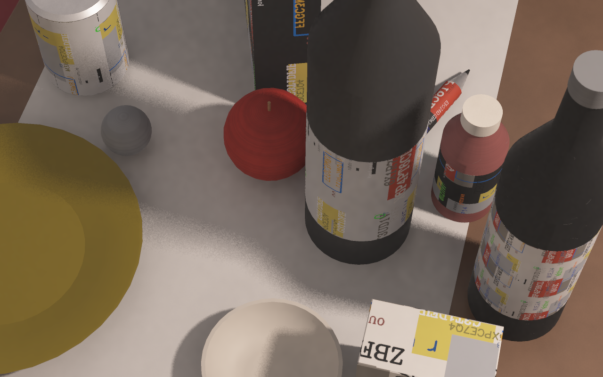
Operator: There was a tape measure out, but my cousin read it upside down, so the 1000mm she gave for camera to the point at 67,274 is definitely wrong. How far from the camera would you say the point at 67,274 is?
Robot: 937mm.
